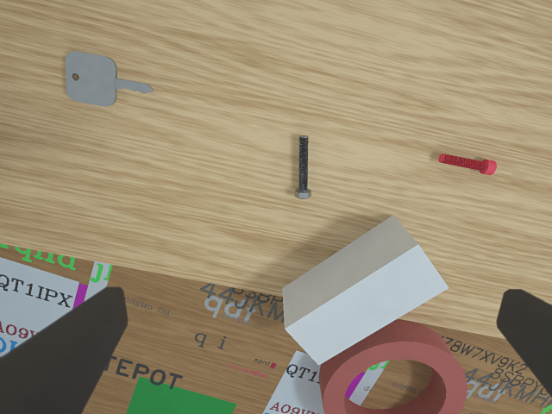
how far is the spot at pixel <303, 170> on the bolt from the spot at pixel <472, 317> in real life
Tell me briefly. Around 0.175 meters.
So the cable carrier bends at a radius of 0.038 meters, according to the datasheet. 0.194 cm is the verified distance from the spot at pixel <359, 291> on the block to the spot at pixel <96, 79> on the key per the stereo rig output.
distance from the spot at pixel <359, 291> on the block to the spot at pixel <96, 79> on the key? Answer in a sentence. 0.194 cm can't be right. It looks like about 0.194 meters.
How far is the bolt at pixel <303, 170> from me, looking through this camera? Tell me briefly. 0.226 meters from the camera.
